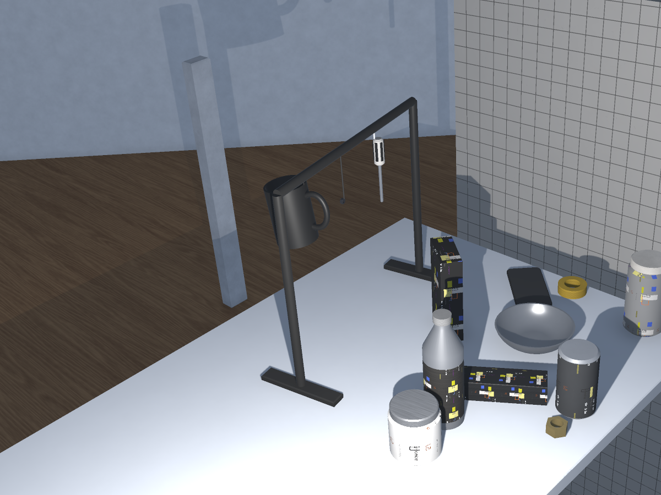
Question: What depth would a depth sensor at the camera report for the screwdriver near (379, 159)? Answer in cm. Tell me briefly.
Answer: The screwdriver near (379, 159) sits 163cm from the camera.

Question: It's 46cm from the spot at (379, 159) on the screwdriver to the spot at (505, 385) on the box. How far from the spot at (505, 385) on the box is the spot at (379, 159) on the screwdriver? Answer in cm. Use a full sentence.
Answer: The segment joining the spot at (379, 159) on the screwdriver and the spot at (505, 385) on the box has a length of 46cm.

